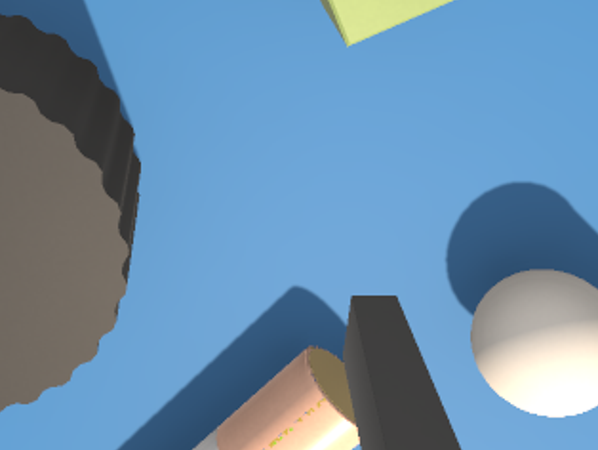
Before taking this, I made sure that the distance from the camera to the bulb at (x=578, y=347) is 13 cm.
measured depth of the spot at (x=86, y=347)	11.4 cm
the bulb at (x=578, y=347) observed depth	13 cm
